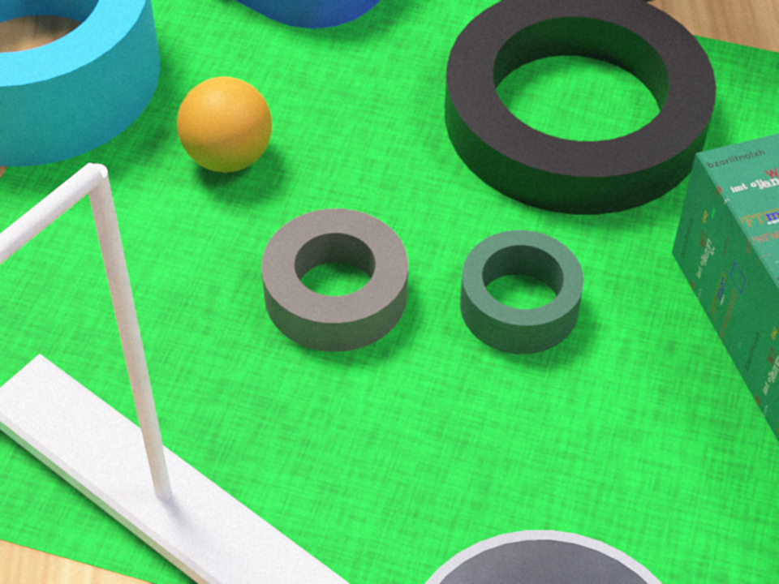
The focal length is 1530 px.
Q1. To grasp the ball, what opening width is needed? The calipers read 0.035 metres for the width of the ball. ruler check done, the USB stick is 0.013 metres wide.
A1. 0.035 metres

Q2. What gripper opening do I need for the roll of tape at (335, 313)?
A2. 0.051 metres

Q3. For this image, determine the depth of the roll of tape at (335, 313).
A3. 0.528 metres

